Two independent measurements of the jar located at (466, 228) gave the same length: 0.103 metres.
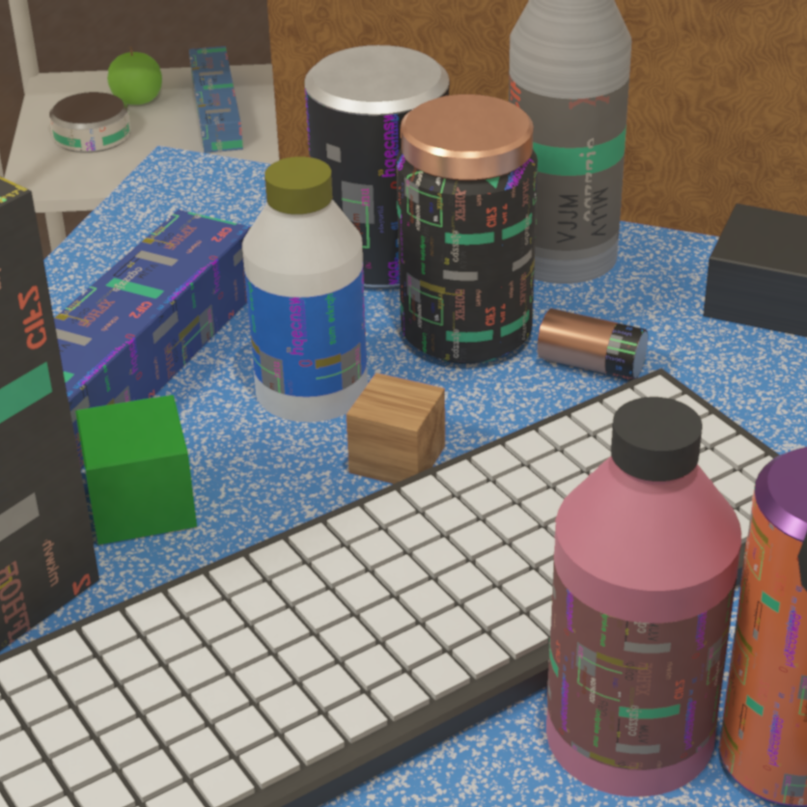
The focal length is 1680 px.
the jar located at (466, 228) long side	0.103 metres.
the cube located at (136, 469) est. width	0.034 metres.
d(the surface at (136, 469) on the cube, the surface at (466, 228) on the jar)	0.153 metres.
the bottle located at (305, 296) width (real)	0.042 metres.
